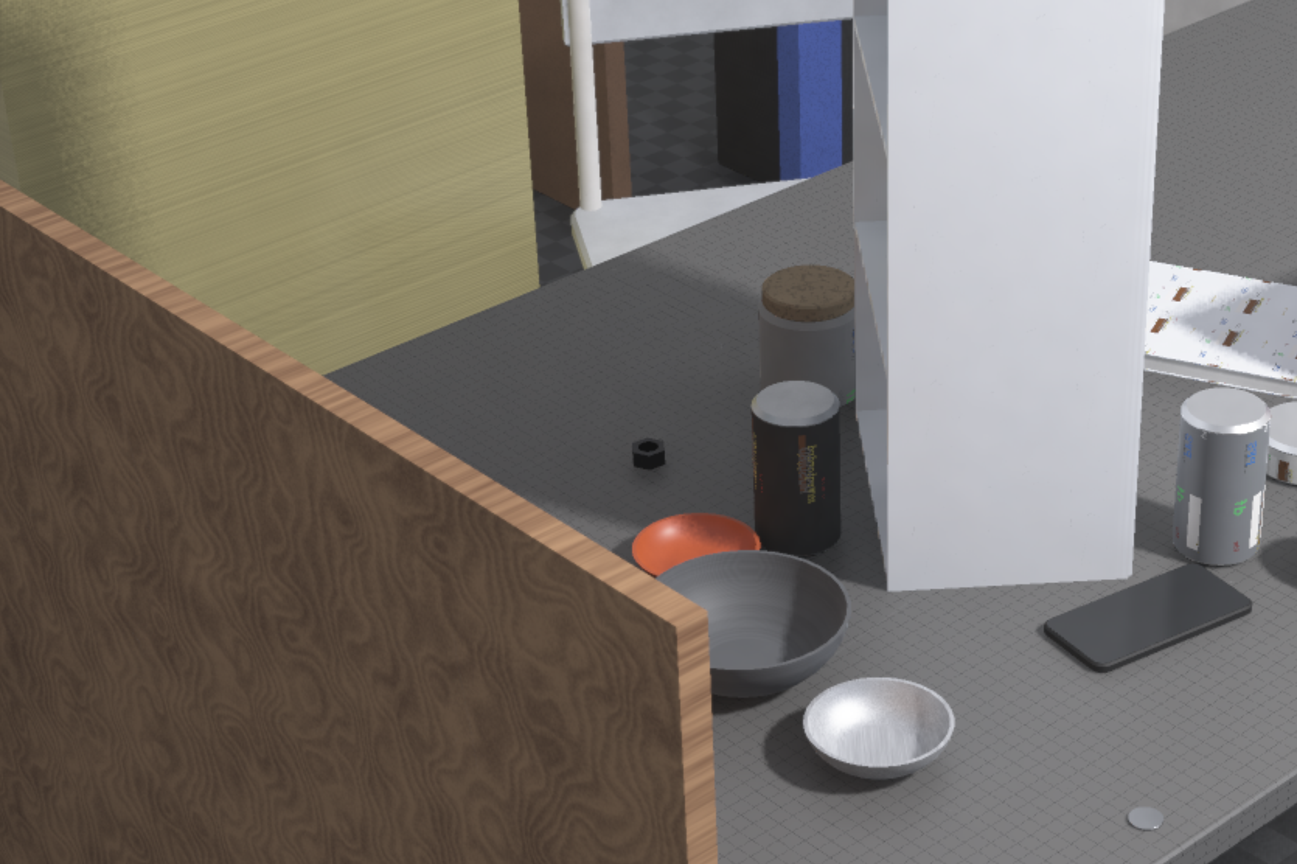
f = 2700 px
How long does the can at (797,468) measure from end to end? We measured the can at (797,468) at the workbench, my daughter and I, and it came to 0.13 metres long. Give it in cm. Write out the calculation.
True size: about 13.0 cm (given)
Answer: 13.0 cm
